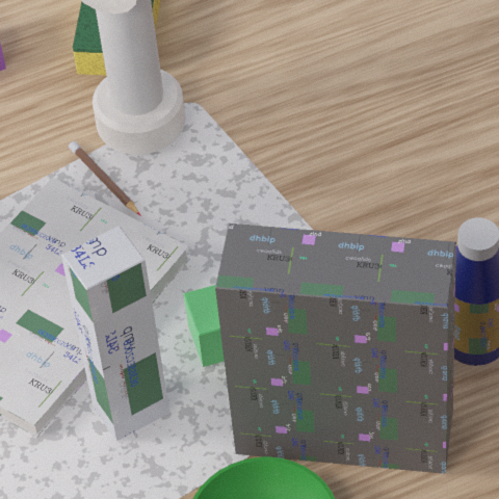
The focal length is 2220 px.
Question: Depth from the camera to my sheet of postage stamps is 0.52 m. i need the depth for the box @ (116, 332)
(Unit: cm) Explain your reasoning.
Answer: Actual span ≈ 5.9 cm
Edge pixels: (79, 341), (155, 325)
Span in the image = √((155 - 79)² + (341 - 325)²) = 78 px
Distance from the camera = focal length · actual span / span in the image = 2220 · 5.9 / 78 = 167.9 cm
